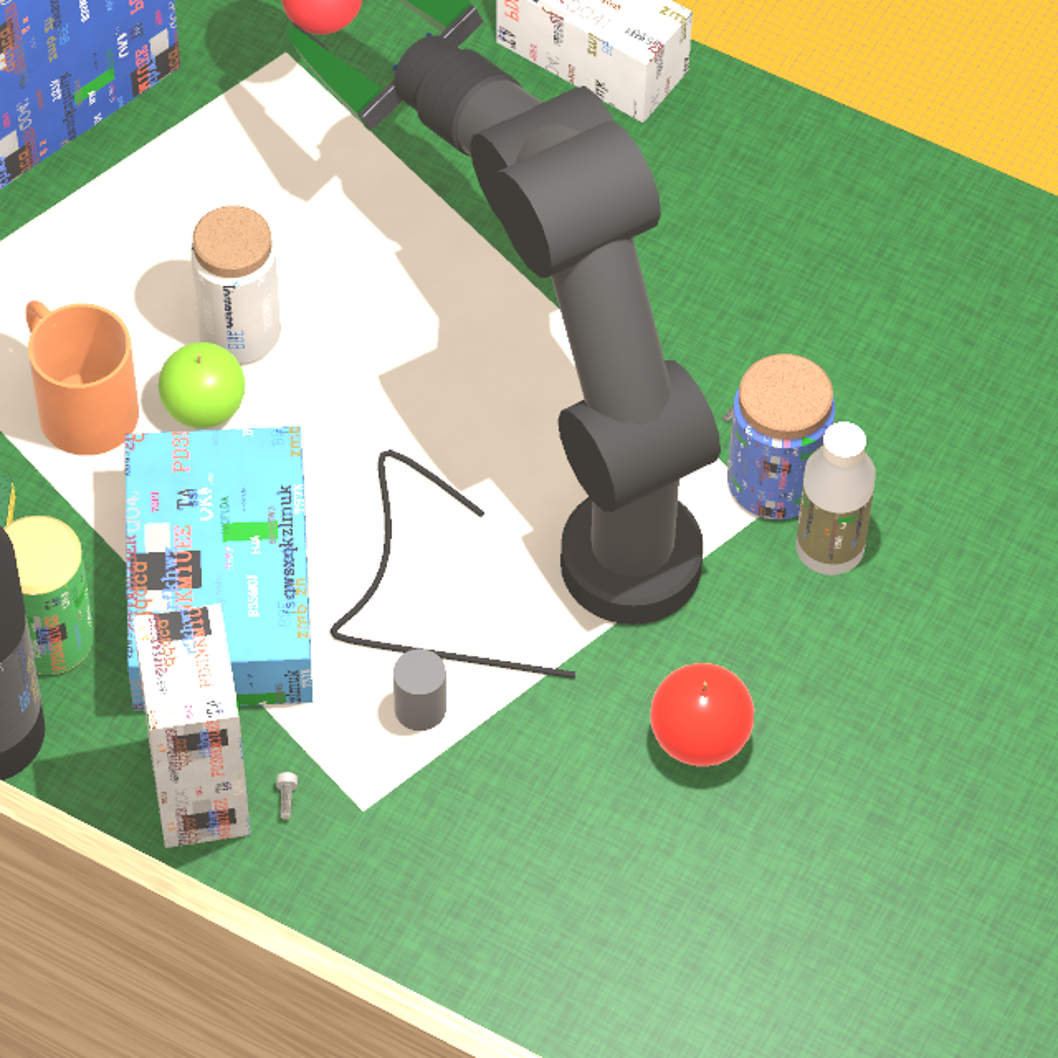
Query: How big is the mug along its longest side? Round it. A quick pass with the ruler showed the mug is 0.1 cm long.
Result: That 0.1 cm doesn't fit this picture. I'd estimate 0.1 m.
